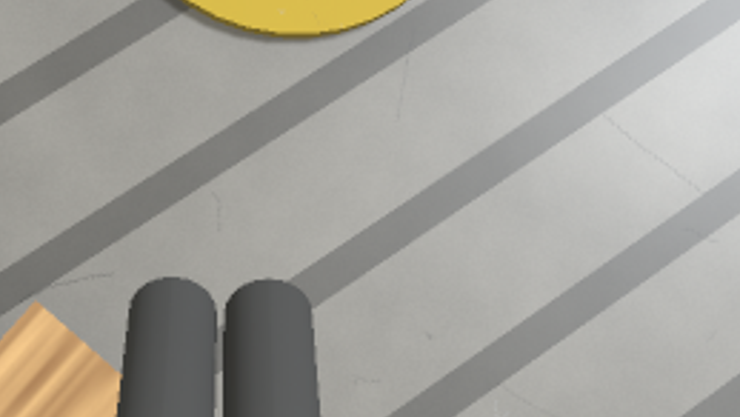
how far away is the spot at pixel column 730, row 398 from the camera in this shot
About 36.1 cm.

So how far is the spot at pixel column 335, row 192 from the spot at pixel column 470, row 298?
About 4.3 cm.

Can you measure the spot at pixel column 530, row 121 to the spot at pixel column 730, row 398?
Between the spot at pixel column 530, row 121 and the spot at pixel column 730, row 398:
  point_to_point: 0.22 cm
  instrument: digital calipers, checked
About 8.6 cm, going by the photo. Is 0.22 cm a typo?

